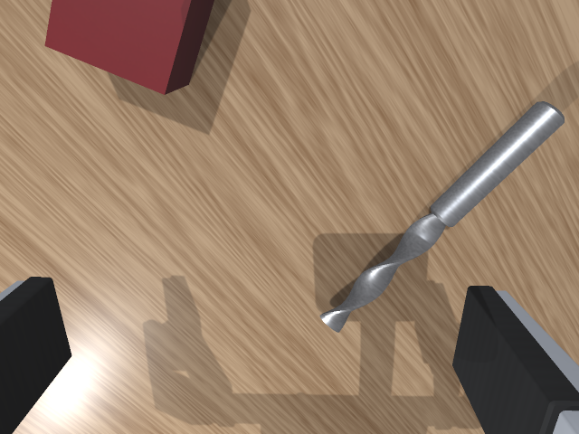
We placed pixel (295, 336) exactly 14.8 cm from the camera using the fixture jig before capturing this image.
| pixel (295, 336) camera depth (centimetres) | 14.8 |
